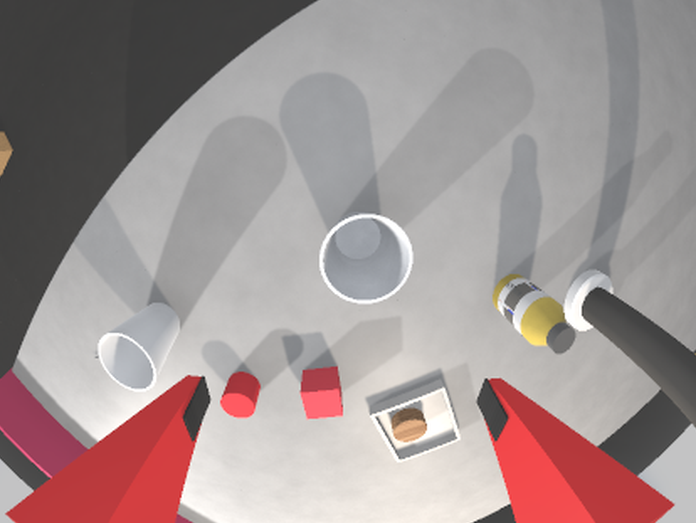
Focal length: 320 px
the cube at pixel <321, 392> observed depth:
0.345 meters
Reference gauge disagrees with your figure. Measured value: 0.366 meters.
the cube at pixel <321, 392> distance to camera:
0.366 meters
